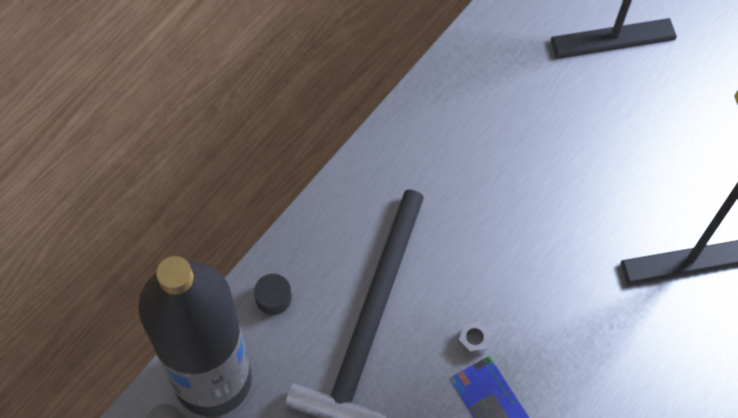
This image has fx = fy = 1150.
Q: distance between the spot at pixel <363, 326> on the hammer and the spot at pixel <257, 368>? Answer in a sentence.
From the spot at pixel <363, 326> on the hammer to the spot at pixel <257, 368> it is 0.129m.
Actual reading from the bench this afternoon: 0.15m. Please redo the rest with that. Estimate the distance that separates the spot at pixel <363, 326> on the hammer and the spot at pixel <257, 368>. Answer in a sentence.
Measured in 3D, the distance from the spot at pixel <363, 326> on the hammer to the spot at pixel <257, 368> is 0.15m.
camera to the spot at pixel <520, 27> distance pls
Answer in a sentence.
In camera coordinates, the spot at pixel <520, 27> has a depth of 1.749m.
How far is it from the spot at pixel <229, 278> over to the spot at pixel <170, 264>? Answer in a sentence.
Taking depth into account, the spot at pixel <229, 278> and the spot at pixel <170, 264> are 0.387m apart.
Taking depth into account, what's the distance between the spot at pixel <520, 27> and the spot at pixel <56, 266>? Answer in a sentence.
The spot at pixel <520, 27> and the spot at pixel <56, 266> are 1.234m apart.
